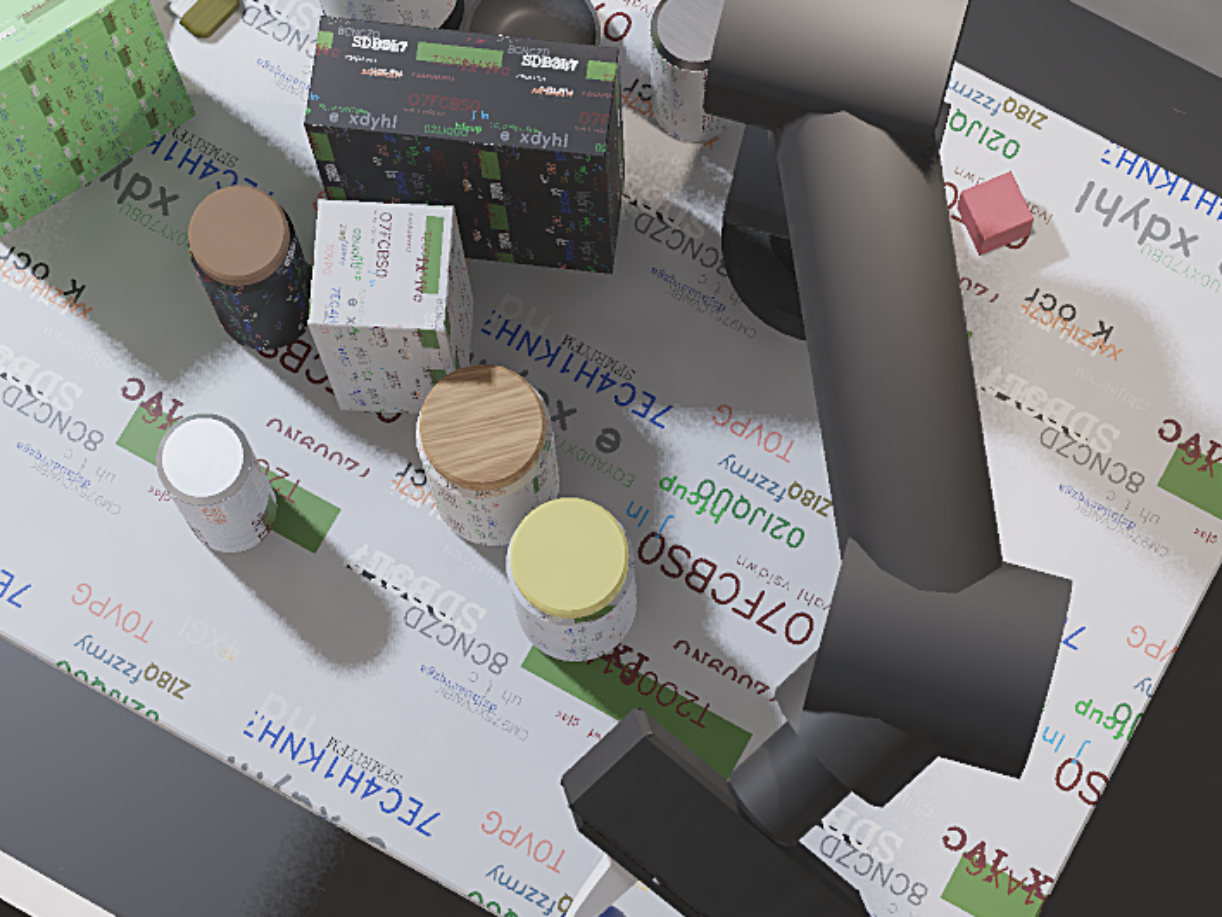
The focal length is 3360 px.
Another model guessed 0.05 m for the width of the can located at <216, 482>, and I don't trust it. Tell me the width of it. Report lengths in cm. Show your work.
Distance ≈ 187.1 cm
Endpoints: (176, 503), (258, 462)
Size in the image = sqrt((258 - 176)^2 + (503 - 462)^2) = 92 px
Physical size = distance * size in the image / focal length = 187.1 * 92 / 3360 = 5.1 cm
